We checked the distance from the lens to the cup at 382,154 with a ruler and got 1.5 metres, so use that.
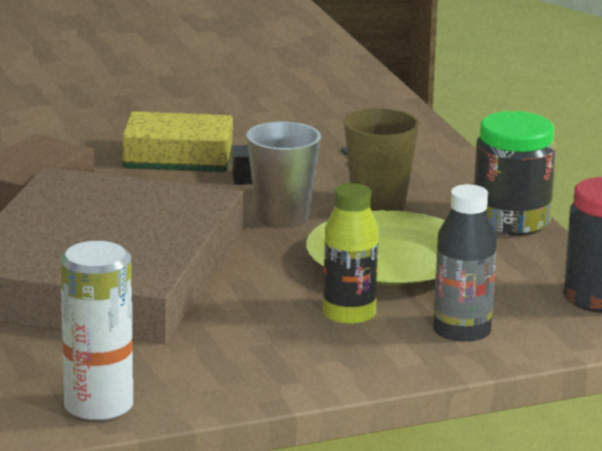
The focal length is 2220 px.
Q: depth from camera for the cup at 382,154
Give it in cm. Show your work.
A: Depth ≈ 150.0 cm (as stated)
So the depth is 150.0 cm.
